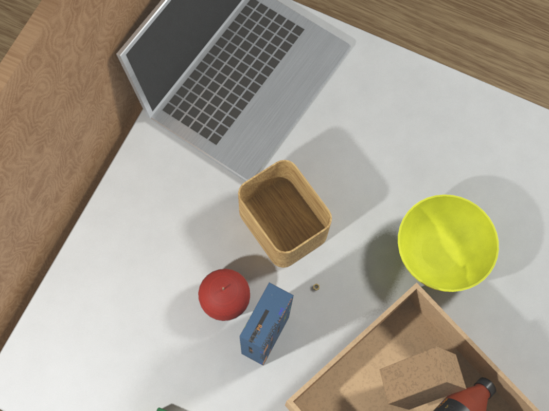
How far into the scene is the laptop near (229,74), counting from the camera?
139.9 centimetres
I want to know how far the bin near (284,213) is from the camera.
133.3 centimetres
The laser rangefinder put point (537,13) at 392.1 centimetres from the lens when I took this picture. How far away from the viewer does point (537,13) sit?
392.1 centimetres
